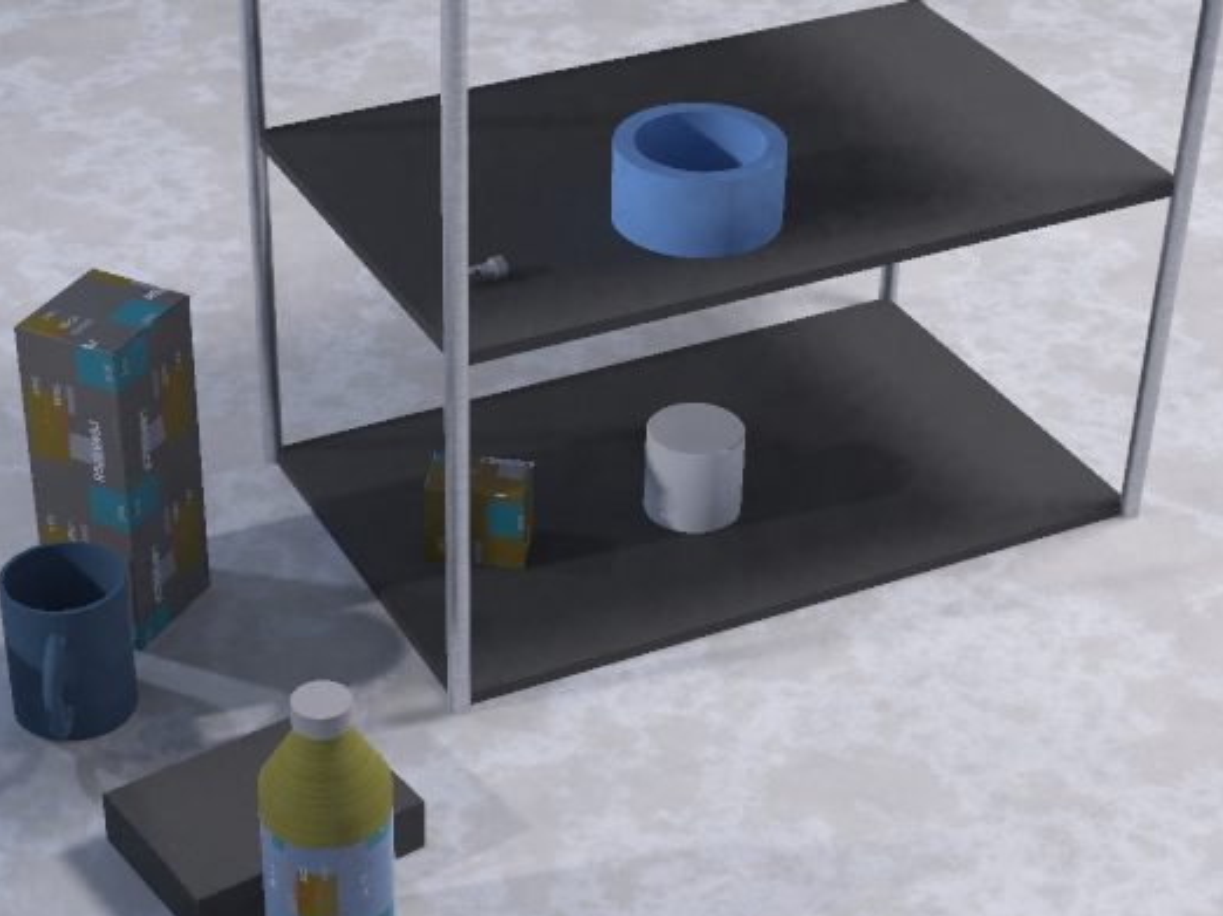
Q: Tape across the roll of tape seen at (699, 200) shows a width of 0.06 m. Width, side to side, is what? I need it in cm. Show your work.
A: Physical size = 6.0 cm, as given
Answer: 6.0 cm
